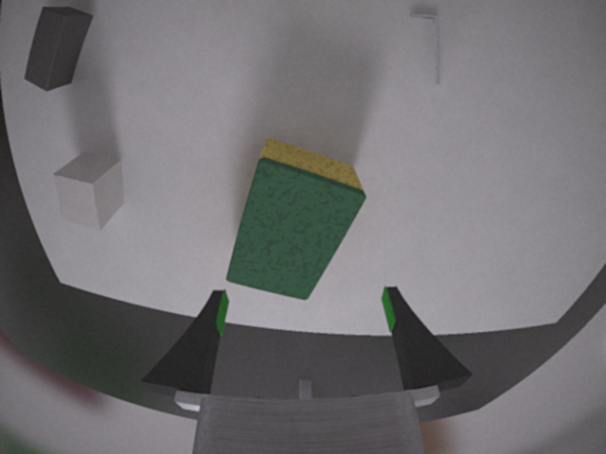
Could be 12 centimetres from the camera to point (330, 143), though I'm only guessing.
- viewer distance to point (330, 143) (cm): 16.8
